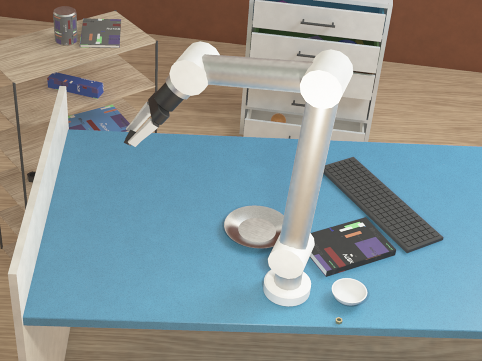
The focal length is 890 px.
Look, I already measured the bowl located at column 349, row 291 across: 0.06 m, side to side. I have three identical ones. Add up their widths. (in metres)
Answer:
It works out to 0.18 m.
